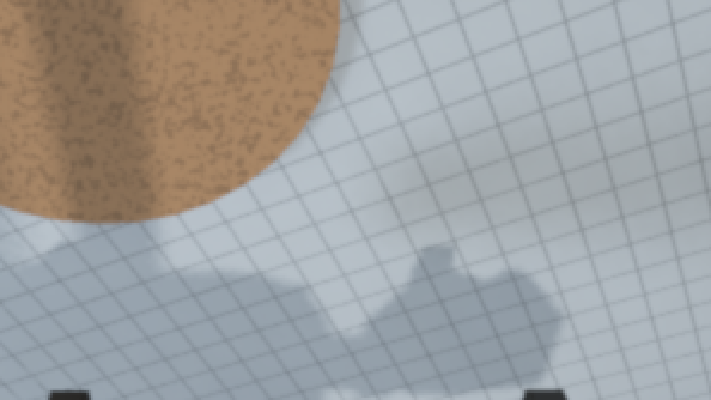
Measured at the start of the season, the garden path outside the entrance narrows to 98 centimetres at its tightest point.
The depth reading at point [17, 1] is 14.5 centimetres.
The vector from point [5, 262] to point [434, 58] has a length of 10.1 centimetres.
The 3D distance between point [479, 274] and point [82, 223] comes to 8.6 centimetres.
